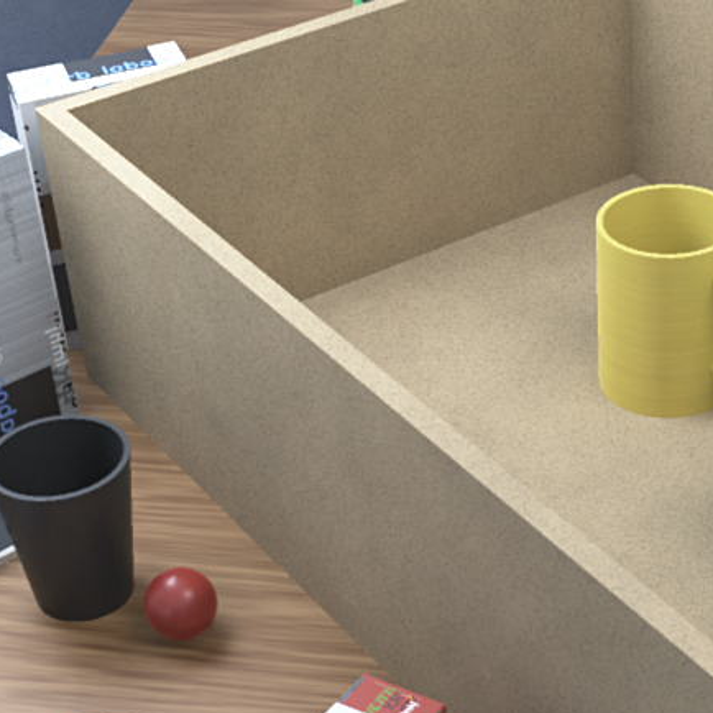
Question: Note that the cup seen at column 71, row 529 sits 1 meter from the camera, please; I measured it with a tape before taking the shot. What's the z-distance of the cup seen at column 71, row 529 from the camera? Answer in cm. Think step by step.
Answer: Depth = 100.0 cm (given)
So the depth is 100.0 cm.
